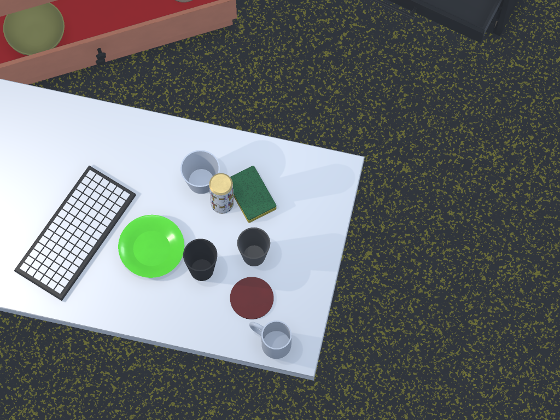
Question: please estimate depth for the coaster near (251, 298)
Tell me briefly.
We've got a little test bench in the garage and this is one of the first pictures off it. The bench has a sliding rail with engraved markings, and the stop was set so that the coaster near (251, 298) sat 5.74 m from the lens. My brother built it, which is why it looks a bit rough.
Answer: It's 5.74 m away.

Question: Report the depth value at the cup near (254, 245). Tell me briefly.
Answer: The depth is 5.79 m.

